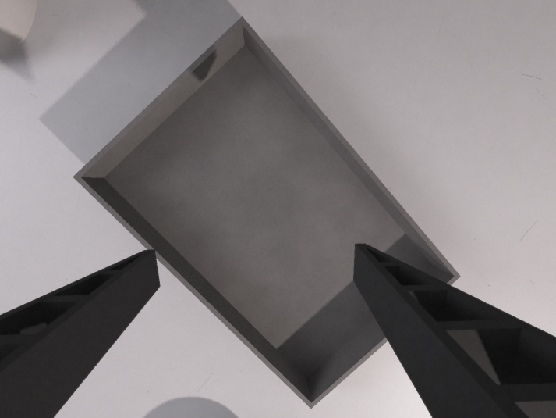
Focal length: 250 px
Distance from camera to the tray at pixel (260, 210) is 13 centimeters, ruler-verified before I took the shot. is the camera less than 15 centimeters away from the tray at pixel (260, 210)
Yep.
